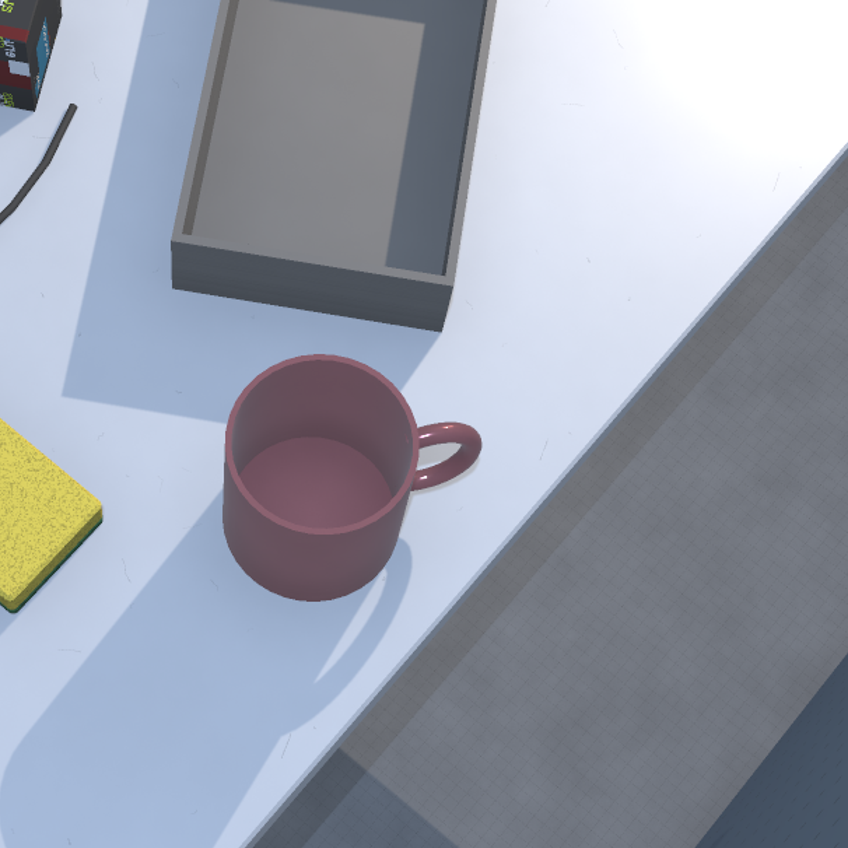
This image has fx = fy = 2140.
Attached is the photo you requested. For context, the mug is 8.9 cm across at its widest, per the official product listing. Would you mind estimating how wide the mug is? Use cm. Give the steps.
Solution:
Physical span: about 8.9 cm, as given
There's nothing to calculate: the width is 8.9 cm.
